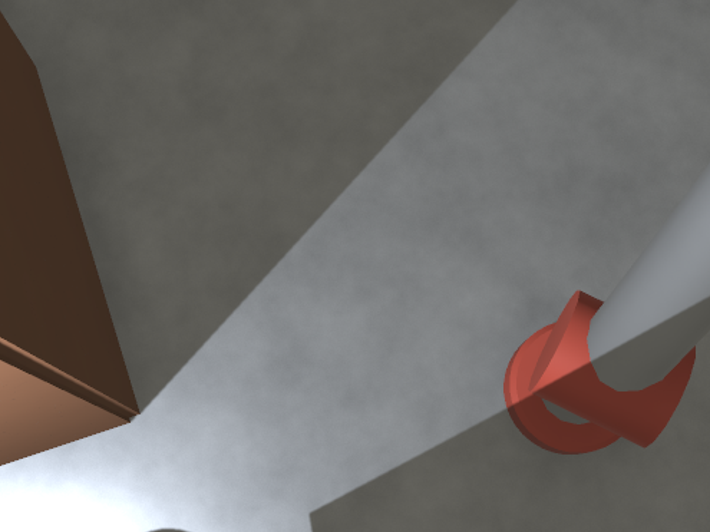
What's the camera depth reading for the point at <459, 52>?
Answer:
0.886 metres
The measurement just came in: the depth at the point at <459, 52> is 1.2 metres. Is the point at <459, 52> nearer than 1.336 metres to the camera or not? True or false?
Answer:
True
